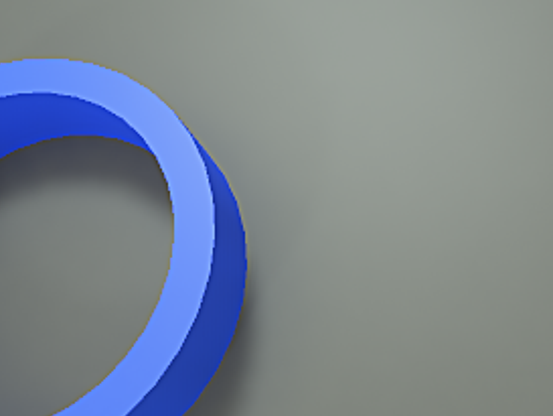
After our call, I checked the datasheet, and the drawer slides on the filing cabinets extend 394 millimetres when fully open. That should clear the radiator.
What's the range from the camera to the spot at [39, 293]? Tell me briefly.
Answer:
Somewhere near 231 millimetres.
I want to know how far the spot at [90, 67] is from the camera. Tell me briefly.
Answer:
Somewhere near 220 millimetres.
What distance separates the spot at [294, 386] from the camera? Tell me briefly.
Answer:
Roughly 208 millimetres from the viewpoint.
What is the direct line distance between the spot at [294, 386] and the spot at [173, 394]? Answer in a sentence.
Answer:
That's roughly 26 millimetres.
